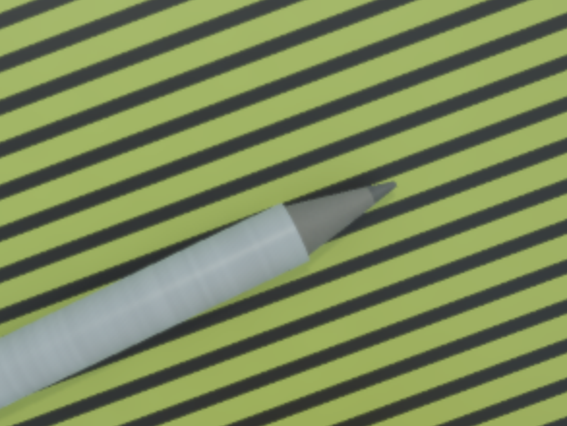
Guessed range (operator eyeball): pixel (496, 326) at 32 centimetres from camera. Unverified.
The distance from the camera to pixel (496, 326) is 26.1 centimetres.
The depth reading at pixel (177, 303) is 23.5 centimetres.
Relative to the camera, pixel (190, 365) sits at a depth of 25.2 centimetres.
